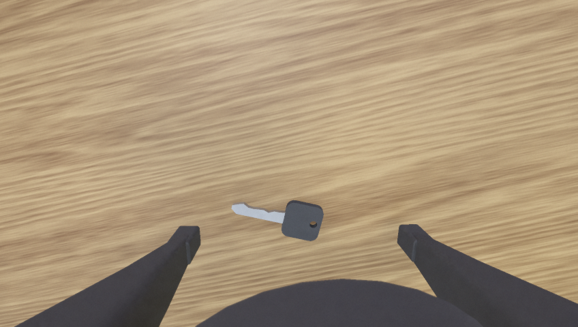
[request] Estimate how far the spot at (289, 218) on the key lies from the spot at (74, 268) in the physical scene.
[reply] 13.1 cm.
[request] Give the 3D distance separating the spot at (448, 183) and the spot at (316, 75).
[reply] 8.8 cm.
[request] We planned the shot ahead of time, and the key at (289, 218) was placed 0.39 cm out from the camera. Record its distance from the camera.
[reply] About 14 cm, going by the photo. Is 0.39 cm a typo?
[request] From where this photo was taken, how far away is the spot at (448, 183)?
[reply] 13.7 cm.
